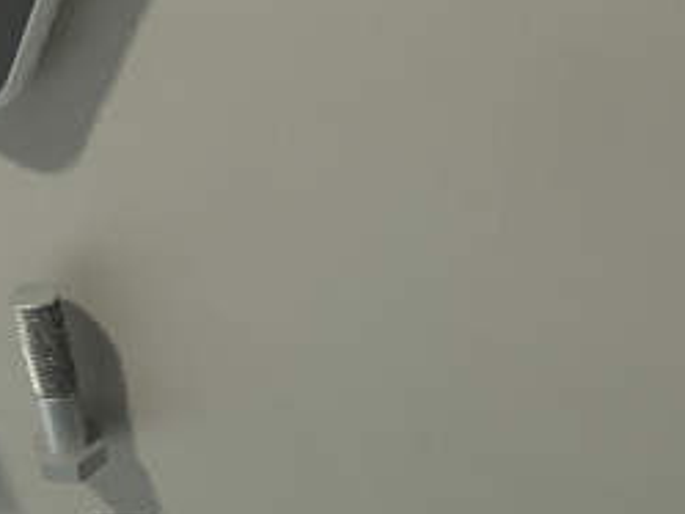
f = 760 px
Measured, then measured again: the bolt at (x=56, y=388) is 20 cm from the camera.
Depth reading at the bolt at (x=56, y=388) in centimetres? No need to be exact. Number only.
20

